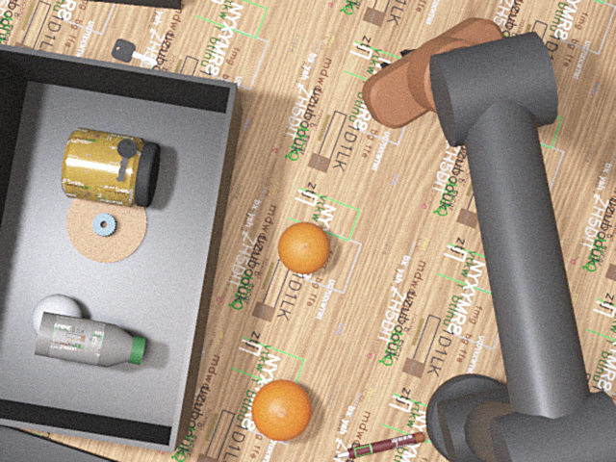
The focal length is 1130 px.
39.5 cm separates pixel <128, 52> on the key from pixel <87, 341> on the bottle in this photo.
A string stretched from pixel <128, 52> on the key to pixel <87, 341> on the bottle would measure 39.5 cm.
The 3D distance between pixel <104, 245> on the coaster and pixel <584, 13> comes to 71.3 cm.
